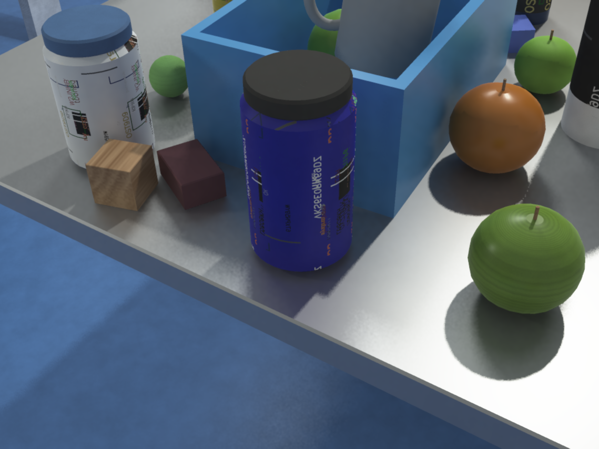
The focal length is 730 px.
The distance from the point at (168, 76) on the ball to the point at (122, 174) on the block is 18 cm.
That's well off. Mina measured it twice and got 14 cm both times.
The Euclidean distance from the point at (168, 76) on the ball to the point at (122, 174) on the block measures 14 cm.
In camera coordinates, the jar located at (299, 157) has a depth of 38 cm.
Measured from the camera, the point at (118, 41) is 47 cm away.
